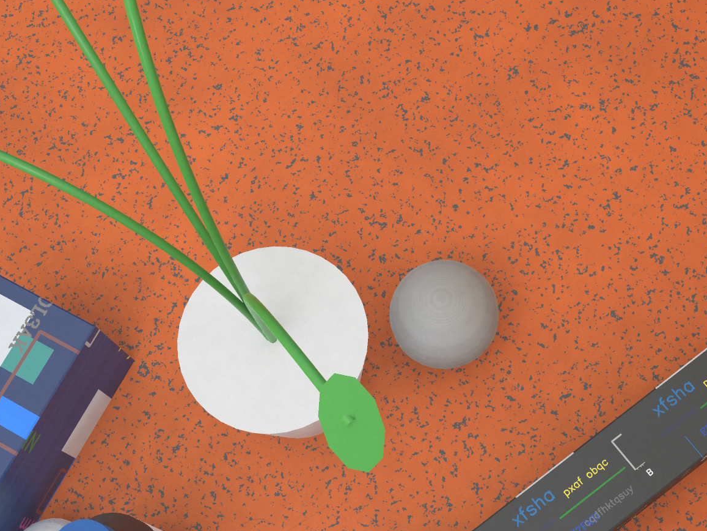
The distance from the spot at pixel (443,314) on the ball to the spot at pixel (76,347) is 184 mm.
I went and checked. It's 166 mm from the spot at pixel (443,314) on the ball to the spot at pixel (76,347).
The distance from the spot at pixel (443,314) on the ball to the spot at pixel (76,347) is 166 mm.
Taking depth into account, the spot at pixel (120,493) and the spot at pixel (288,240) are 150 mm apart.
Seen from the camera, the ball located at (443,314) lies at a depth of 580 mm.
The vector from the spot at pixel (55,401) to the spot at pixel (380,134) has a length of 214 mm.
